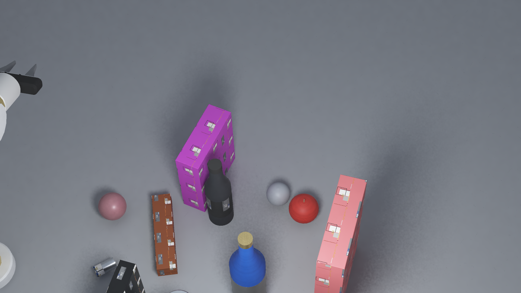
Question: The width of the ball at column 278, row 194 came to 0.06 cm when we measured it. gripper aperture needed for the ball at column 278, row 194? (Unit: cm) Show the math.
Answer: 0.06 cm can't be right, so I'll go by the picture.
Depth ≈ 209.5 cm
Edge pixels: (266, 194), (290, 194)
Apparent size = 290 − 266 = 24 px
Focal length ≈ 890 px
Physical size = depth × apparent size ÷ focal length = 209.5 × 24 ÷ 890 = 5.6 cm
